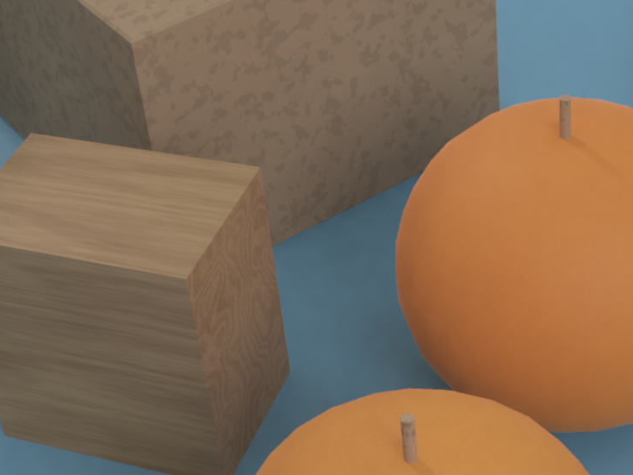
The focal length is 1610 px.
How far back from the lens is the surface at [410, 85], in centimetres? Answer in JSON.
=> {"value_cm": 45.8}
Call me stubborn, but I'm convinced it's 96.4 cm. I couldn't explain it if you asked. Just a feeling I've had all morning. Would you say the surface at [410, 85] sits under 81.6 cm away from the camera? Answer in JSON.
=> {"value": true}
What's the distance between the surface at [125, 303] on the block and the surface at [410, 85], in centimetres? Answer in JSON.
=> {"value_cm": 13.4}
